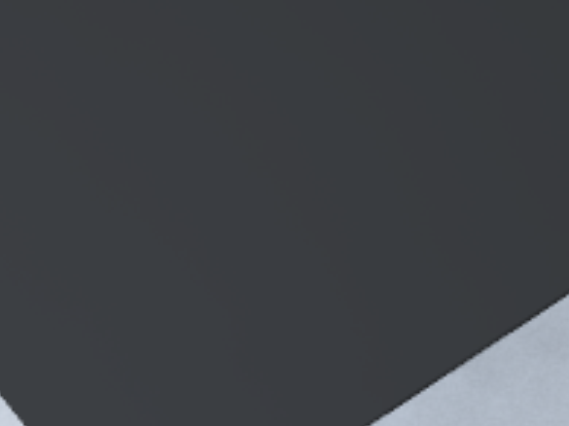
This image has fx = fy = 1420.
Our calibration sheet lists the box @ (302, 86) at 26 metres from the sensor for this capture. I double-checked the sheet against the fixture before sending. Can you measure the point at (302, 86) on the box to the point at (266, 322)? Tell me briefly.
Straight line: 0.039 metres.

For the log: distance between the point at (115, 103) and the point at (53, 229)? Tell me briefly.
0.025 metres or so.

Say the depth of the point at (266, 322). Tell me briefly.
Around 0.23 metres.

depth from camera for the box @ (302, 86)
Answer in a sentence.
I think there's been a mix-up: it looks like 0.219 metres, not 26 metres.

